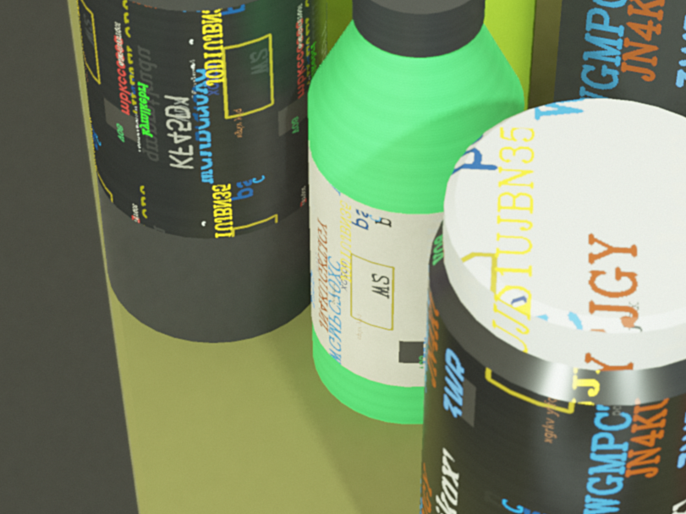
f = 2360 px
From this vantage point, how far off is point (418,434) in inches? 23.6 in
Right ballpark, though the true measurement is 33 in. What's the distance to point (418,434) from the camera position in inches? 33 in
